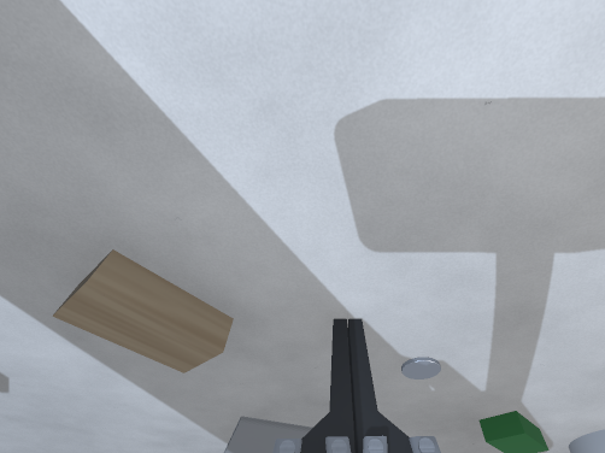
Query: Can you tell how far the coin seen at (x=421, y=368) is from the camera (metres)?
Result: 0.144 metres.
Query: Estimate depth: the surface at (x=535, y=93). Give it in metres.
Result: 0.067 metres.
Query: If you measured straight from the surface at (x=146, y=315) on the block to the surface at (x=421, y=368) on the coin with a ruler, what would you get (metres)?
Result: 0.12 metres.
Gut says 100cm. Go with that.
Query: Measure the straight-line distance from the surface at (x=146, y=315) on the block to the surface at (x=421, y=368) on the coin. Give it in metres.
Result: 0.12 metres.
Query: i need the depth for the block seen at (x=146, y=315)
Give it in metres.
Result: 0.11 metres.
